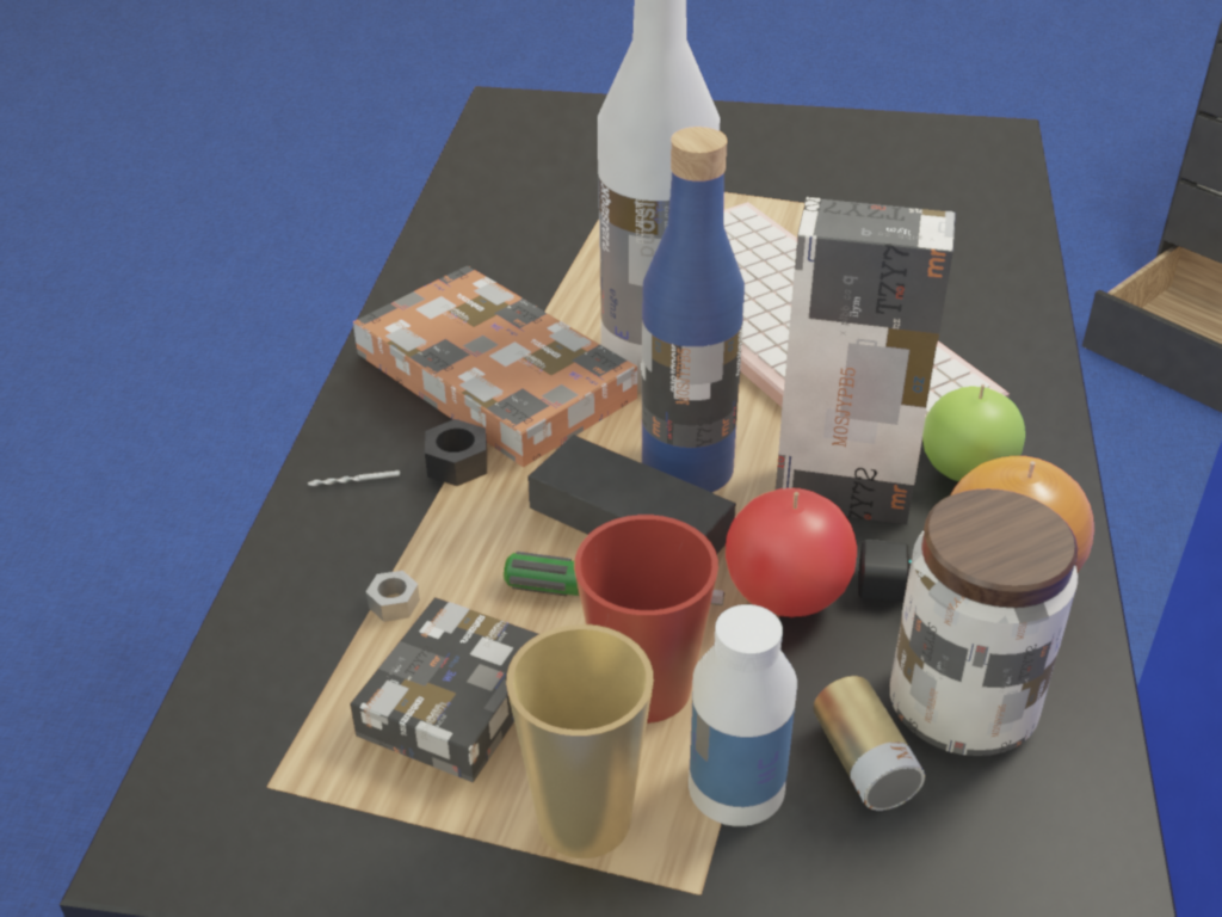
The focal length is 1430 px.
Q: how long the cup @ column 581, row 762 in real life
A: around 11.6 centimeters
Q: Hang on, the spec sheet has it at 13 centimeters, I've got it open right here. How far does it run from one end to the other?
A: 13 centimeters
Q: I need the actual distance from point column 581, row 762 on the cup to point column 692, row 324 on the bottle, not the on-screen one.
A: around 31.8 centimeters
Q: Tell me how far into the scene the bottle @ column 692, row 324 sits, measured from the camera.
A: around 91.2 centimeters
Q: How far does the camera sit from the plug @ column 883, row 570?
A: around 90.8 centimeters
